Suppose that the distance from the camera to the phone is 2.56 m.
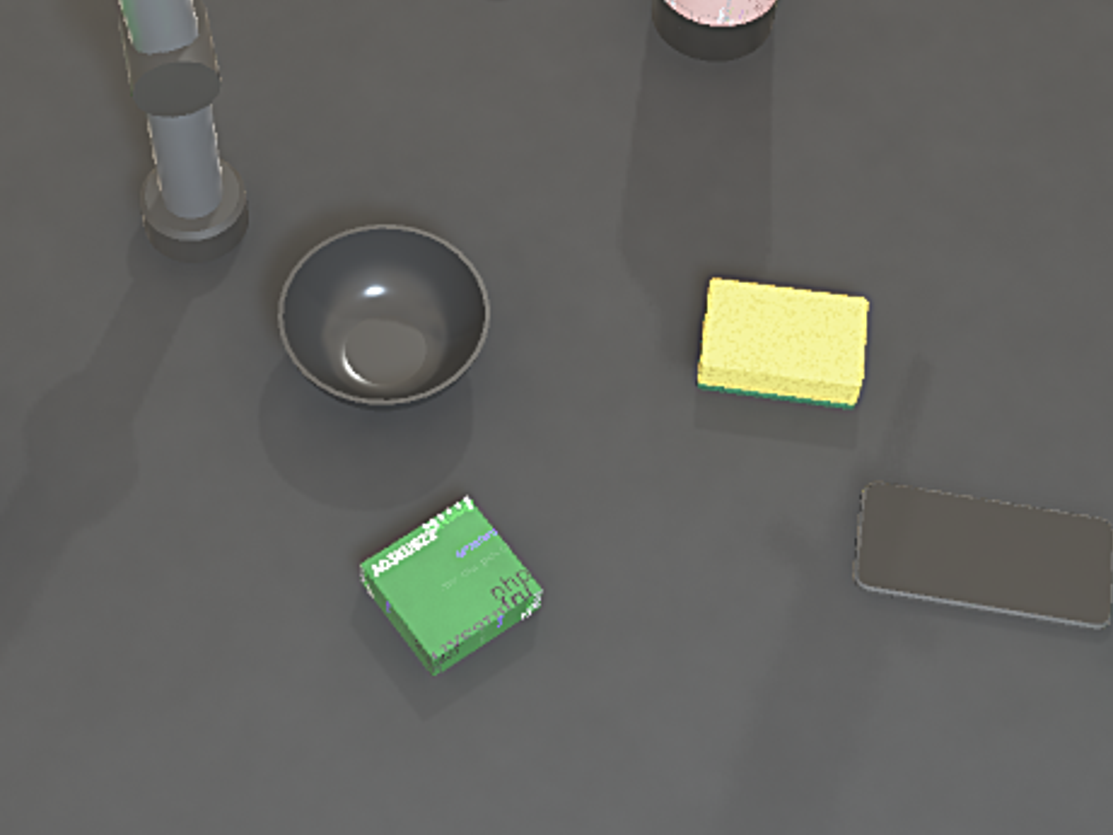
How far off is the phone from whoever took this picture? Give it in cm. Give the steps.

Depth = 256.0 cm (given)
There's nothing to calculate: the depth is 256.0 cm.
